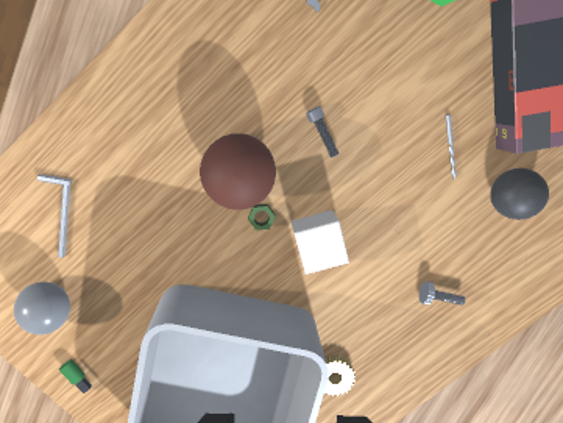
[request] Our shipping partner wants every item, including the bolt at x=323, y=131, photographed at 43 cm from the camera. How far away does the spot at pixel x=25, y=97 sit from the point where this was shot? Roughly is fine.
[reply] 36 cm
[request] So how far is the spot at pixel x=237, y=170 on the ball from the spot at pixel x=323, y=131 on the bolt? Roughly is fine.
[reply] 8 cm
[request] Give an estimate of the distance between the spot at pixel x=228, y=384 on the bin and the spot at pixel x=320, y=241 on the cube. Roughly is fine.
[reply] 17 cm
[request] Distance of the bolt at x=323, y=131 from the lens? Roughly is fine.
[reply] 37 cm
